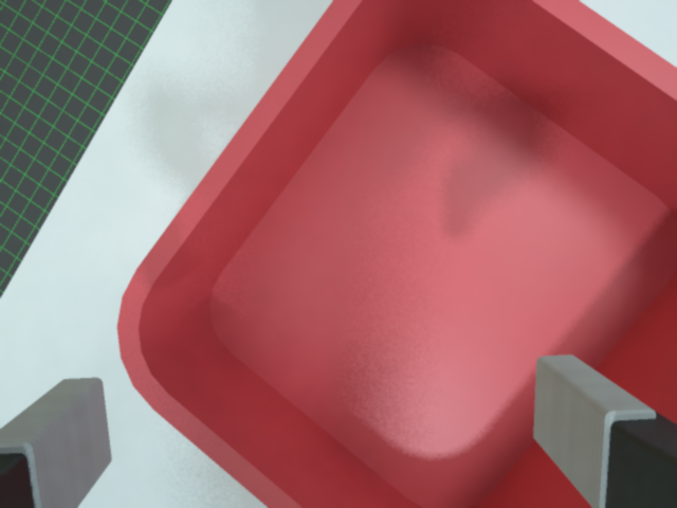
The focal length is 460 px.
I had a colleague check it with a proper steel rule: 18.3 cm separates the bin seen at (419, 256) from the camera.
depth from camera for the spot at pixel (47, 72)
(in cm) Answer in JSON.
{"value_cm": 20.3}
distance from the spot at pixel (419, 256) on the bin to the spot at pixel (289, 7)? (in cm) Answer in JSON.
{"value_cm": 11.6}
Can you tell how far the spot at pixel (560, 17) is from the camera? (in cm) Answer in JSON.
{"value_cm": 12.4}
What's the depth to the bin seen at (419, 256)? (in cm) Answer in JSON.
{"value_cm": 18.3}
